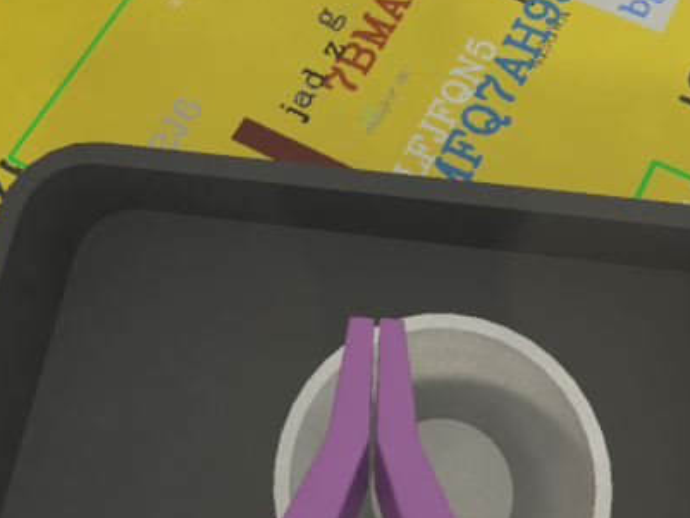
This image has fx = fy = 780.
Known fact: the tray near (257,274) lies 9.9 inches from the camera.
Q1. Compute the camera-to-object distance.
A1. Measured from the camera, the tray near (257,274) is 9.9 inches away.

